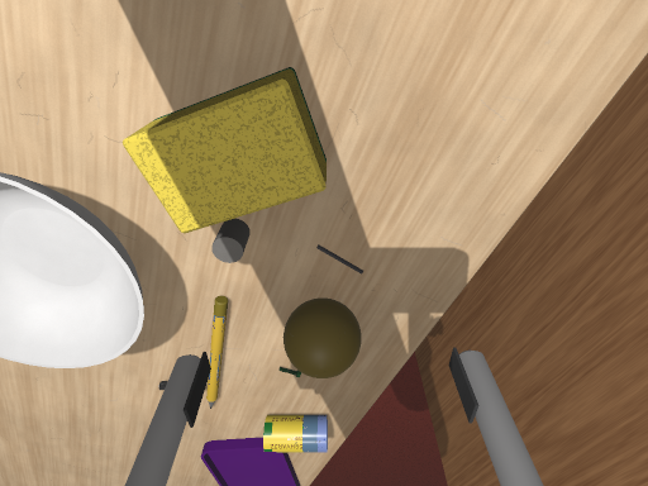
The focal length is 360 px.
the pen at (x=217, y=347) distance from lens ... 11.6 in
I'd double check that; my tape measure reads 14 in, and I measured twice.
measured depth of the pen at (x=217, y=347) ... 14 in
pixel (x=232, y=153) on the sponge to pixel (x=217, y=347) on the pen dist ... 8.7 in
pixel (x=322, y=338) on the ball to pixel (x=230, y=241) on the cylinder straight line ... 4.1 in
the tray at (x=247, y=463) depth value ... 19.8 in
